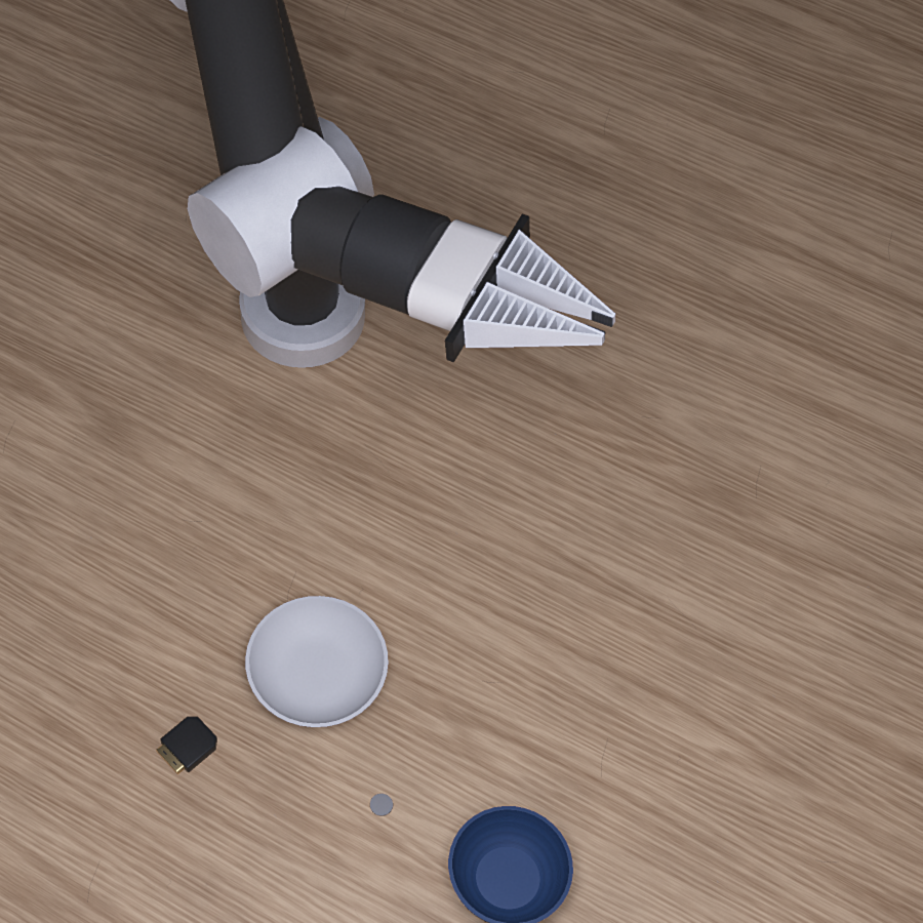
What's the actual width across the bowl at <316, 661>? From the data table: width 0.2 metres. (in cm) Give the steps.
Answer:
Physical span = 20.0 cm (given)
Answer: 20.0 cm
